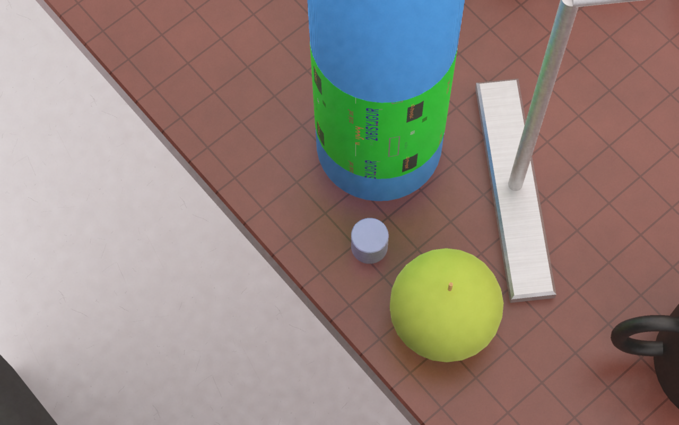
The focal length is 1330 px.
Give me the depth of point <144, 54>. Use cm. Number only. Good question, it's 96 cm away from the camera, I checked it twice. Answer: 96
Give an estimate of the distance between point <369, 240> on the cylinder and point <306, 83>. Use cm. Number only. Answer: 13.7
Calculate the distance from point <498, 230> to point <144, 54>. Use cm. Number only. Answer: 28.4
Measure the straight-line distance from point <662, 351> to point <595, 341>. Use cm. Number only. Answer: 4.8
